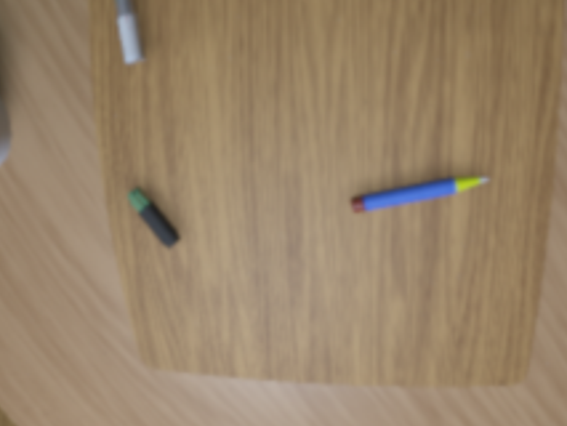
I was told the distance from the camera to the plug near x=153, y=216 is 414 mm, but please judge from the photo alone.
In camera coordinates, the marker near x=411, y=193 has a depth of 308 mm.
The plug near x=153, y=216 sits 358 mm from the camera.
